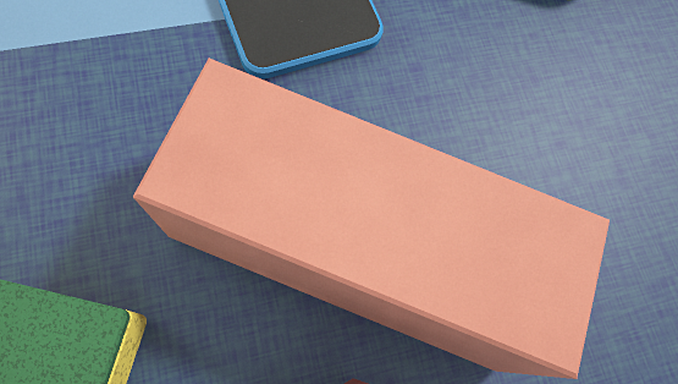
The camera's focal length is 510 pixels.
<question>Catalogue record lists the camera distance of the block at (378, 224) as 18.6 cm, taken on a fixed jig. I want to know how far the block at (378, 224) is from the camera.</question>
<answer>18.6 cm.</answer>
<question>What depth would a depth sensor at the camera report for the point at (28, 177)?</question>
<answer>Approximately 24.4 cm.</answer>
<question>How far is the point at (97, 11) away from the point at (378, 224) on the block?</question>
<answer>Approximately 20.3 cm.</answer>
